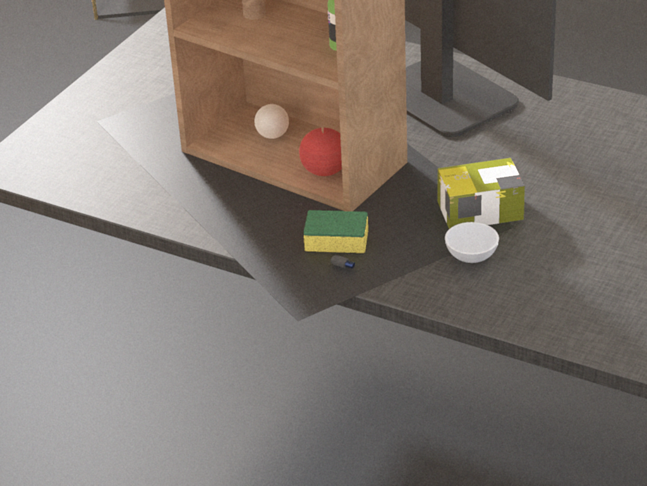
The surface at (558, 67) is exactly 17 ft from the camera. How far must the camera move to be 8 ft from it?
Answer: 9 ft.
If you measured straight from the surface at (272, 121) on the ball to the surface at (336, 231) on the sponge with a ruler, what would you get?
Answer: 1.3 ft.
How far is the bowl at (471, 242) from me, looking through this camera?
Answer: 10.3 ft.
